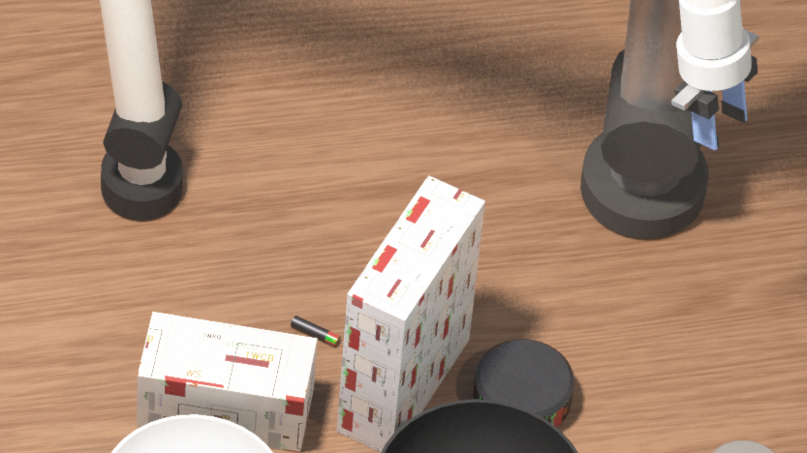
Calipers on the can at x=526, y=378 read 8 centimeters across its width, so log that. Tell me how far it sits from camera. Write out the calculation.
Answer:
True size ~ 8.0 cm (given)
Opposite edges: (480, 361), (572, 392)
Size in the image = sqrt((572 - 480)**2 + (392 - 361)**2) = 97 px
Focal length ~ 4640 px
Depth = focal length * true size / size in the image = 4640 * 8.0 / 97 = 382.7 cm
